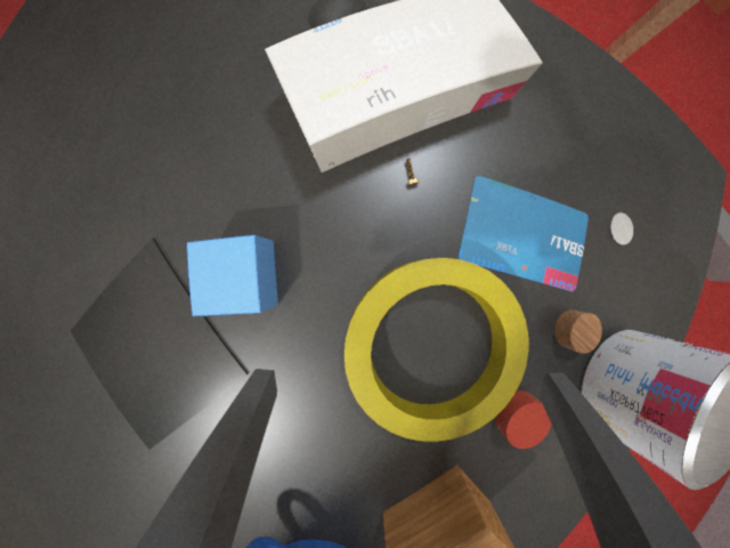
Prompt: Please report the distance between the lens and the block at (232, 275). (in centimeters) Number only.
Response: 17

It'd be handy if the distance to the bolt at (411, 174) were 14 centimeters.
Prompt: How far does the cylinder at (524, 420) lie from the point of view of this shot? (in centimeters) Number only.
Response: 18.7

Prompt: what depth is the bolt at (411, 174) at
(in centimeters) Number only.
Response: 20.3

